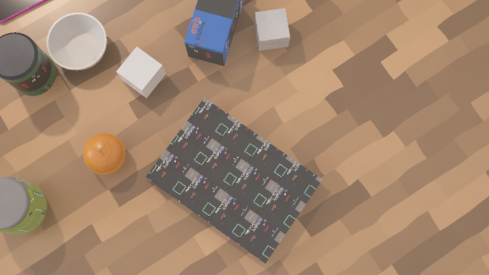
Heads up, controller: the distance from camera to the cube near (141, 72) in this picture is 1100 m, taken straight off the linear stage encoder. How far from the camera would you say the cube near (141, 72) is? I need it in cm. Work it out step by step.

1100 m can't be right, so I'll go by the picture.
Real span ≈ 6.3 cm
Endpoints: (126, 60), (157, 84)
Apparent span = √((157 − 126)² + (84 − 60)²) = 39 px
Focal length ≈ 680 px
Distance = focal length × real span ÷ apparent span = 680 × 6.3 ÷ 39 = 109.8 cm
